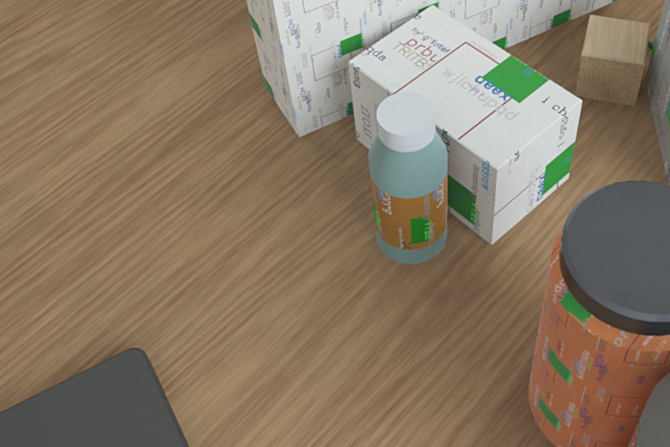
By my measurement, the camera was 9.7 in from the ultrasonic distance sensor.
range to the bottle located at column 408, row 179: 18.2 in
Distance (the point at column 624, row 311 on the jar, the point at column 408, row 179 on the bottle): 6.3 in
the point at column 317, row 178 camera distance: 22.4 in
